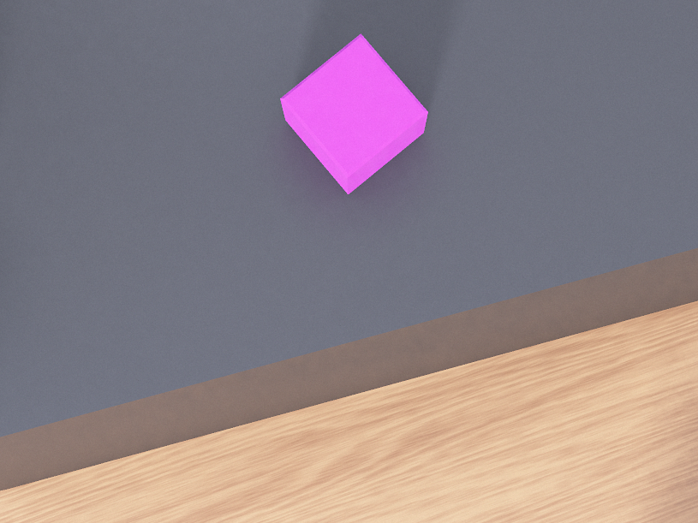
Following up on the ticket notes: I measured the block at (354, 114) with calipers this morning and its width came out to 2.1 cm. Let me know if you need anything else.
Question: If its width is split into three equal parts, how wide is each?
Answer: 0.7 cm.

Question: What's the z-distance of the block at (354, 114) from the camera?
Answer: 25.1 cm.

